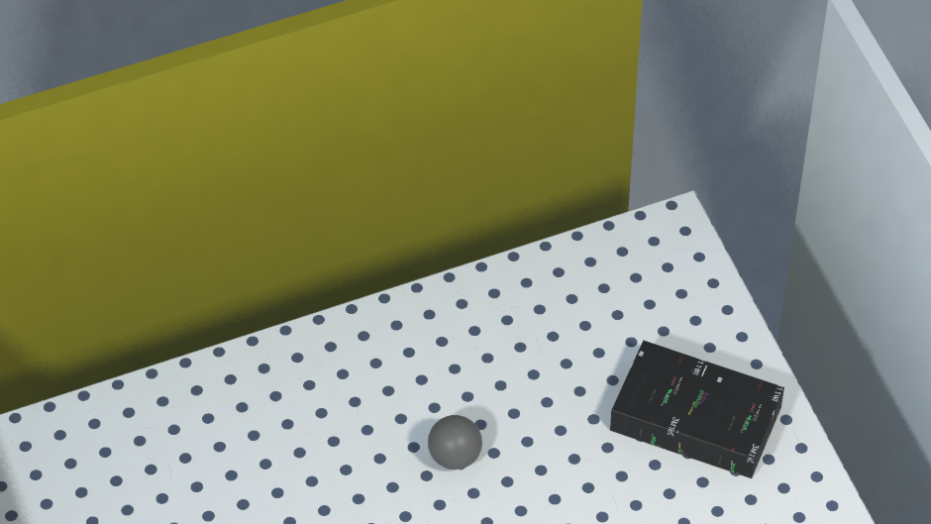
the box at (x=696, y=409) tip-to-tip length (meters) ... 0.16
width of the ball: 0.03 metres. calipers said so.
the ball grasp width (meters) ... 0.03
